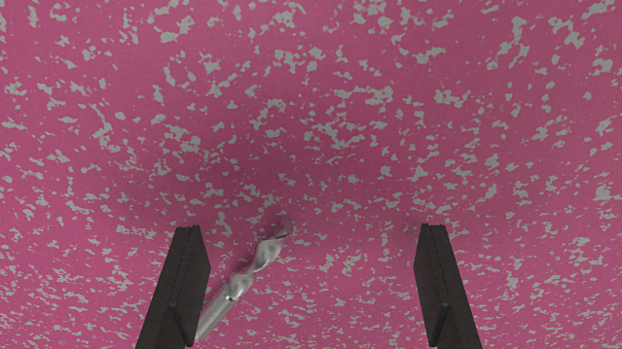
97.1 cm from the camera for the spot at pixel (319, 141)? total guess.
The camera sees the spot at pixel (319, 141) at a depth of 13 cm.
